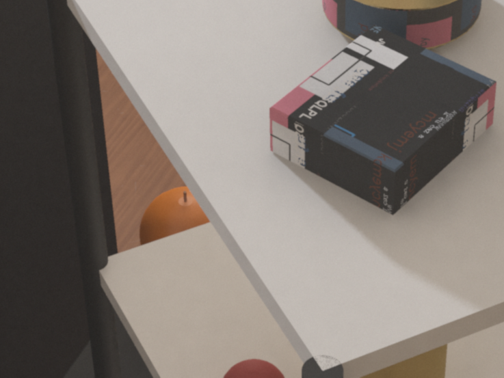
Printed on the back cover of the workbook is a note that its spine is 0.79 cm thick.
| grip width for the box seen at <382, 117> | 8.1 cm |
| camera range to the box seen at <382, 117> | 80.6 cm |
